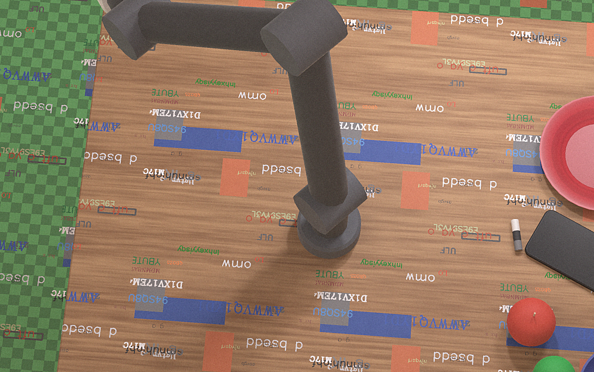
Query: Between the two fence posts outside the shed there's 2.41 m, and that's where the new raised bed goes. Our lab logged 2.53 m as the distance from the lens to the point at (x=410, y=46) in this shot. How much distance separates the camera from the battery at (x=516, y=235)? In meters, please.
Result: about 2.42 m
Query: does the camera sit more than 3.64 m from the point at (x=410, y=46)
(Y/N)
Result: N
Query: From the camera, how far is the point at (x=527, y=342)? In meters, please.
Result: about 2.34 m
